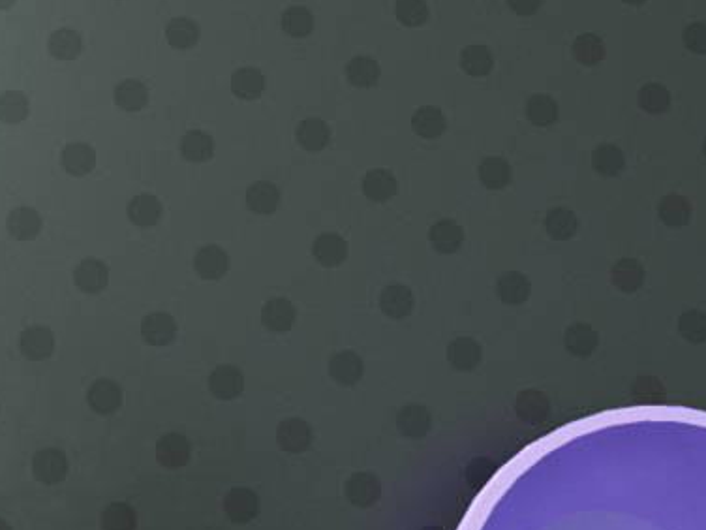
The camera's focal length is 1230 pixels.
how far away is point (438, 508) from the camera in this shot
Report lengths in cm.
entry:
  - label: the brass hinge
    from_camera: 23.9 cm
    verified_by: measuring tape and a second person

28.7 cm

